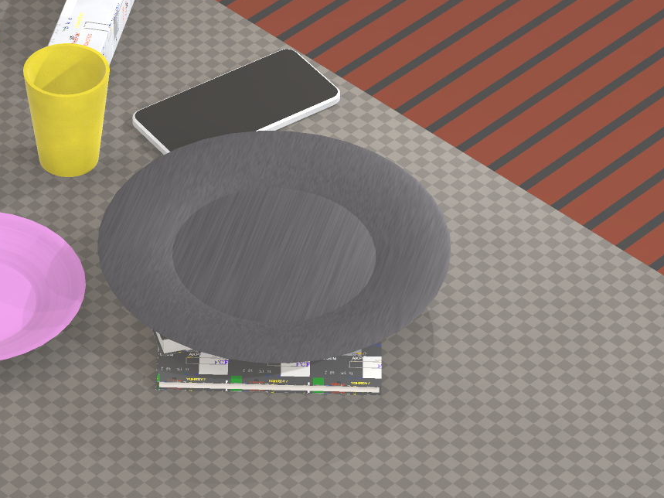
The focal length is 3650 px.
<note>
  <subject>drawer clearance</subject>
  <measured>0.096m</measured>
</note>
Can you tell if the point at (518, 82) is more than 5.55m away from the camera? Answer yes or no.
No.

